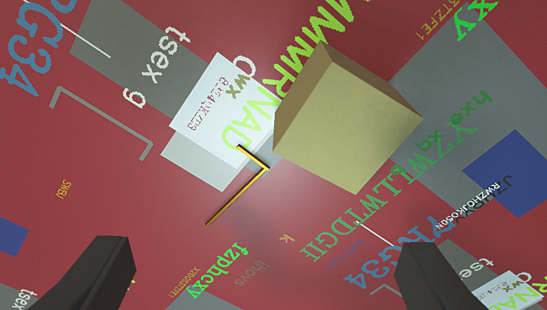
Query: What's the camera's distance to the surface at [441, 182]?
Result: Close to 18.9 cm.
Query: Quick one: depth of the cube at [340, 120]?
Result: I'd estimate 12.4 cm.
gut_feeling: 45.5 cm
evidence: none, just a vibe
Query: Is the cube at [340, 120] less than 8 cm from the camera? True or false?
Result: false
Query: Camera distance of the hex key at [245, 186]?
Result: That's 19.1 cm.
